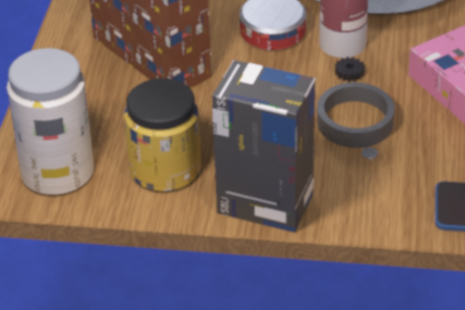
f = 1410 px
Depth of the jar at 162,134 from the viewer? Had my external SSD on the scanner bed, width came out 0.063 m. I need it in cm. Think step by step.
True size ≈ 8.0 cm
Opposite edges: (126, 137), (199, 131)
Size in pixels = √((199 - 126)² + (137 - 131)²) = 73 px
Depth = focal length · true size / size in pixels = 1410 · 8.0 / 73 = 154.5 cm
